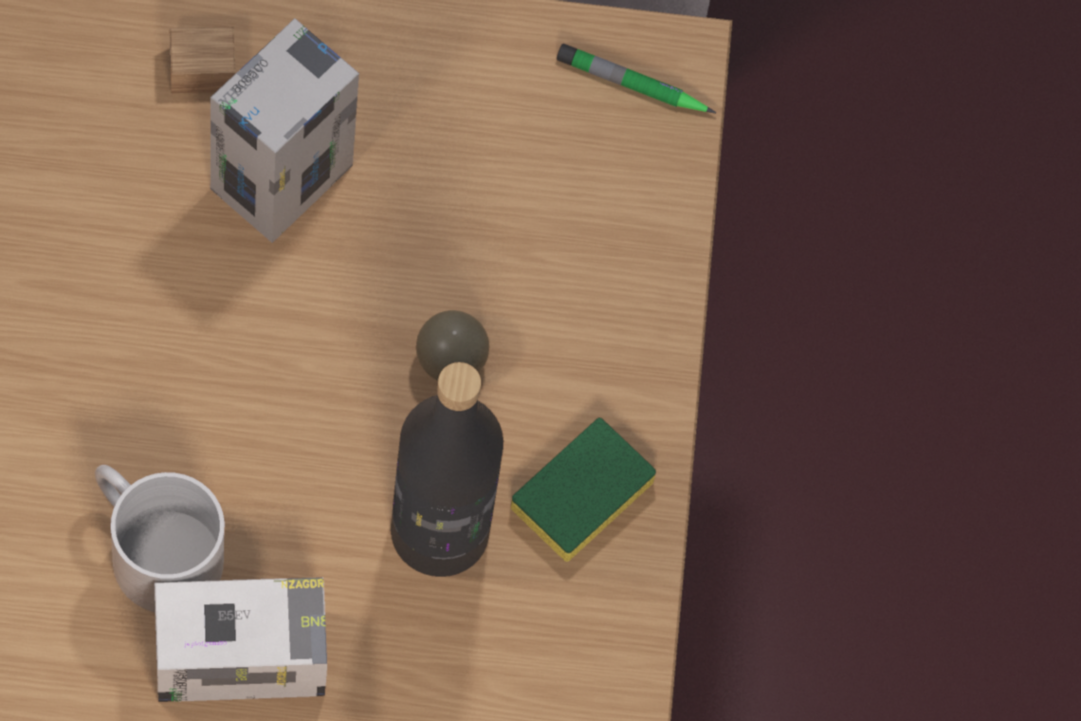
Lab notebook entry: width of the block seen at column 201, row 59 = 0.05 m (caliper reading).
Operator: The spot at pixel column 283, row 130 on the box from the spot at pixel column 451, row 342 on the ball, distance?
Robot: 0.21 m
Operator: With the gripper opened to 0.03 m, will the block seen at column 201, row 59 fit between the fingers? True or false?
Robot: false
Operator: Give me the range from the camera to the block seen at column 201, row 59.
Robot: 3.77 m
